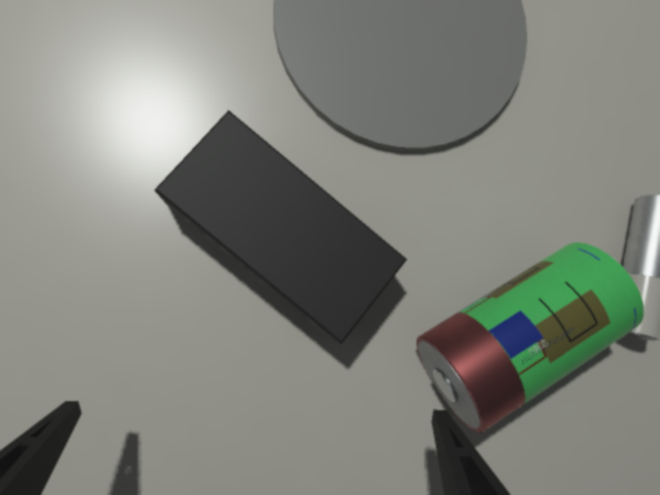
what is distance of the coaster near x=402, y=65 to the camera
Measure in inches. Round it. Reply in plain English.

7 inches.

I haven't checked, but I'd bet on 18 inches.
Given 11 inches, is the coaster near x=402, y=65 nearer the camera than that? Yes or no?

yes

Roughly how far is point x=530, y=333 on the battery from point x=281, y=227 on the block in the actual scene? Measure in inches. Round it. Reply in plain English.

About 3 inches apart.

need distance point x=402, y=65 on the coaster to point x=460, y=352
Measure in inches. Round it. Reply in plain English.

It's about 4 inches.

